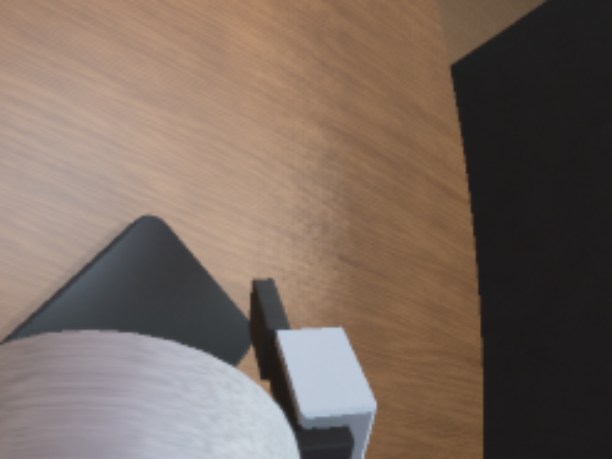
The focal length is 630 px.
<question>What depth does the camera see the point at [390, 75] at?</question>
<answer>18.2 inches.</answer>
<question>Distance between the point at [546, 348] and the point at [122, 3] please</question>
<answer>21.3 inches.</answer>
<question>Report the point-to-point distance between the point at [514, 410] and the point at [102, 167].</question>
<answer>21.1 inches.</answer>
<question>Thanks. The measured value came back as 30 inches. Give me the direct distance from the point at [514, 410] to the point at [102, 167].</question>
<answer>30 inches.</answer>
